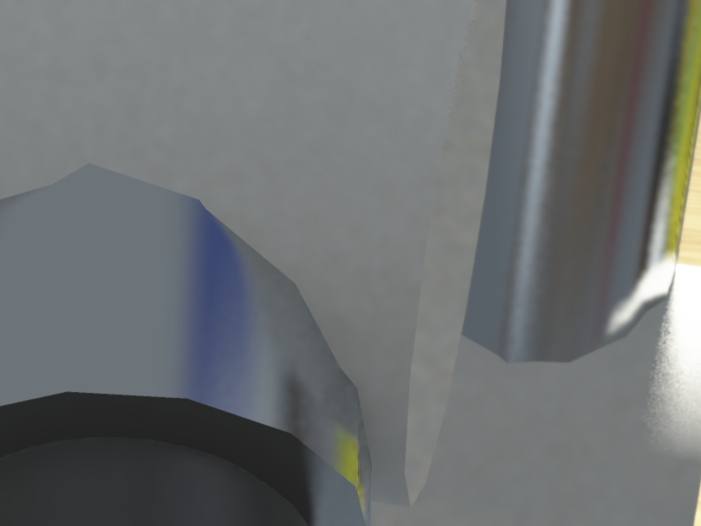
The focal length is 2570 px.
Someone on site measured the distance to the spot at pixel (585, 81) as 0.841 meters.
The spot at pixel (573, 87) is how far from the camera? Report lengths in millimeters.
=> 842 mm
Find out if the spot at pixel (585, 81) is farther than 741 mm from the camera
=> yep
